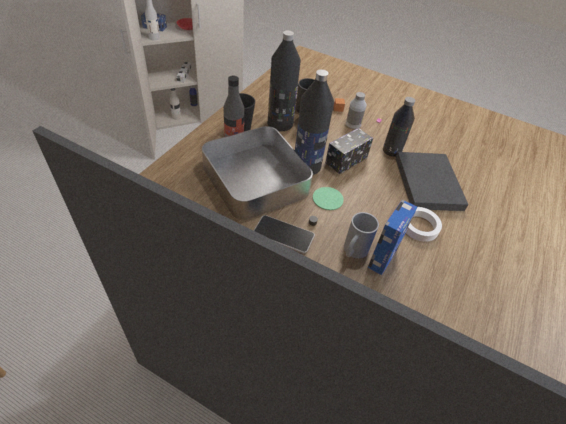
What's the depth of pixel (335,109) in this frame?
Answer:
146.1cm
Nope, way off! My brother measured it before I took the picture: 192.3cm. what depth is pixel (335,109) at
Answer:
192.3cm
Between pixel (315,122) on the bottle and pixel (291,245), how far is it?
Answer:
43.8cm
